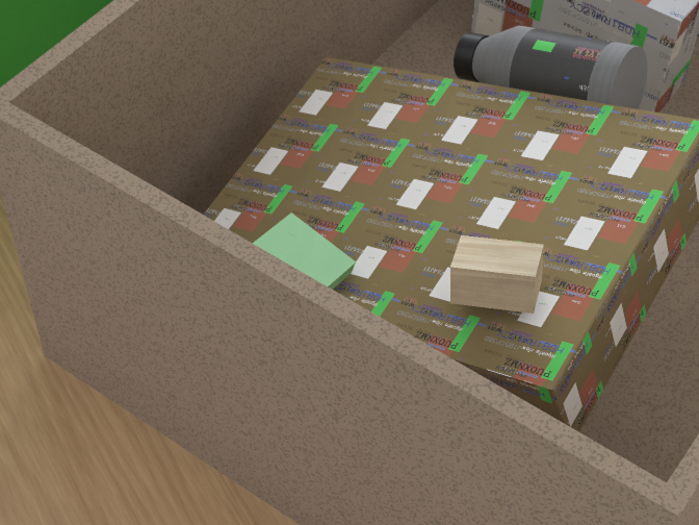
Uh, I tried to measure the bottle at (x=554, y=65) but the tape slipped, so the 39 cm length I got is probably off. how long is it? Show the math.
Distance from the camera ≈ 78.8 cm
Opposite edges: (456, 47), (646, 78)
Size in pixels = √((646 − 456)² + (78 − 47)²) = 193 px
Focal length ≈ 1280 px
Actual size = distance from the camera × size in pixels ÷ focal length = 78.8 × 193 ÷ 1280 = 11.9 cm
